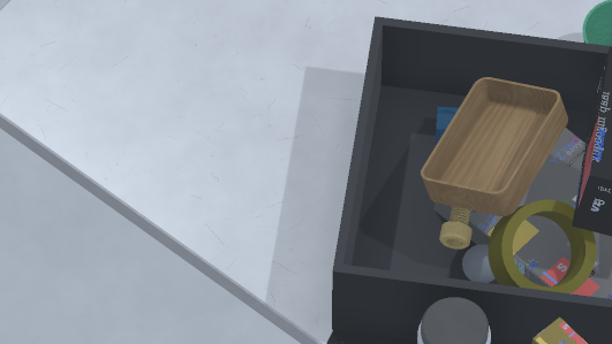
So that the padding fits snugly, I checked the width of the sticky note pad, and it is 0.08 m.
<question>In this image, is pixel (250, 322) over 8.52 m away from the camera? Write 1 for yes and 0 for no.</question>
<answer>0</answer>
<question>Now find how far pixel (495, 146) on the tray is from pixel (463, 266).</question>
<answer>Just about 0.12 m.</answer>
